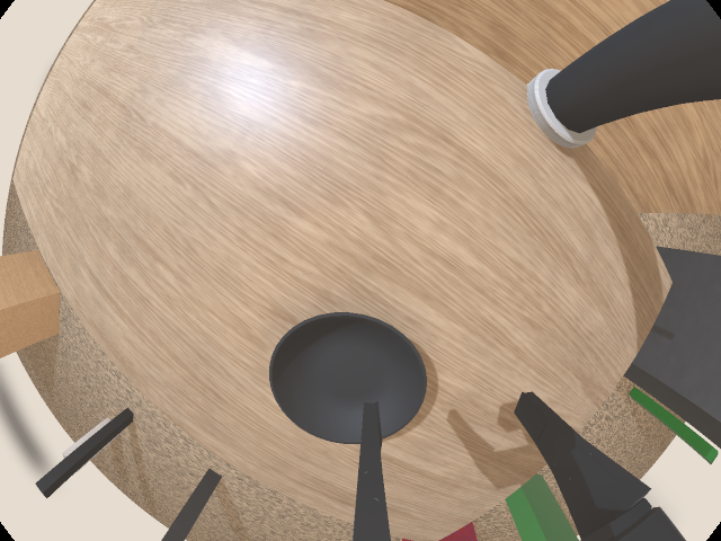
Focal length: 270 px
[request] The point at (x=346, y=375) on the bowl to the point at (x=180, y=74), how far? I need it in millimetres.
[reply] 402 millimetres
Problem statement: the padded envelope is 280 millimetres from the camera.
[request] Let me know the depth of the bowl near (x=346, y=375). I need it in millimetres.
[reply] 259 millimetres
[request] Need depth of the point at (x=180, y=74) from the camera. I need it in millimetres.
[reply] 222 millimetres
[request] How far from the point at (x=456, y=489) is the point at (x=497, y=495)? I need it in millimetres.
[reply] 86 millimetres
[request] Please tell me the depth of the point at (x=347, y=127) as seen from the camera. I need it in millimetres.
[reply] 227 millimetres
